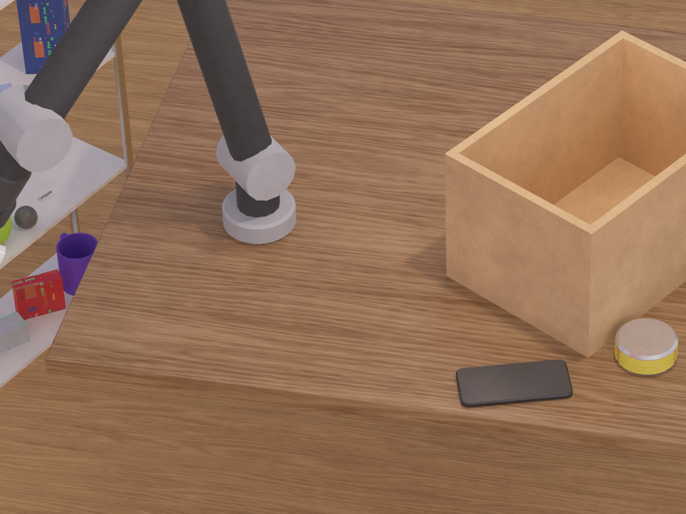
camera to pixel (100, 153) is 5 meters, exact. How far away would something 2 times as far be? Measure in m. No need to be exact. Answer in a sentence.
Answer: That comes to 10 meters.
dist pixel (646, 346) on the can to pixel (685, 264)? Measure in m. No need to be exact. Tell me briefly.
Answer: Straight line: 0.2 meters.
